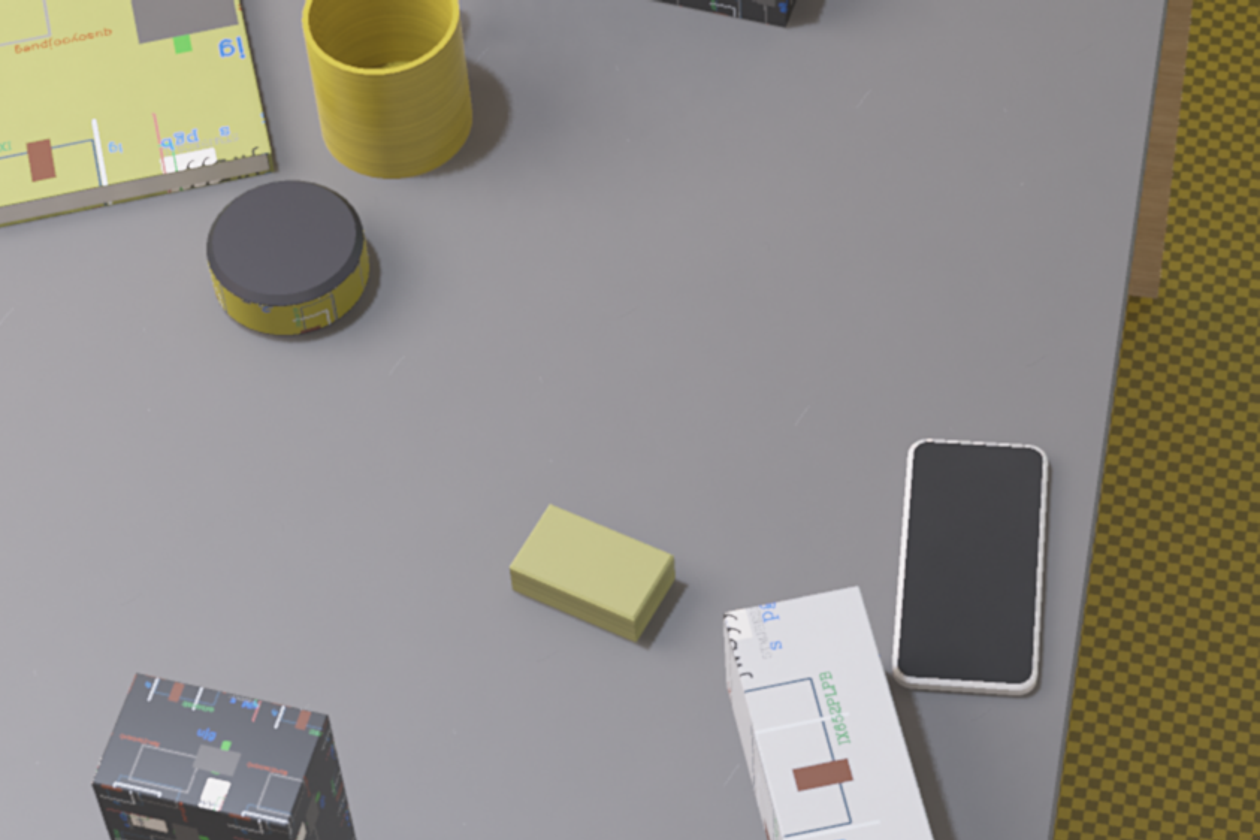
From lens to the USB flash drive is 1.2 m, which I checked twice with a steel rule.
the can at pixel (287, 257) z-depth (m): 1.9
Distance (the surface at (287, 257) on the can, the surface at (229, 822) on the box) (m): 0.4
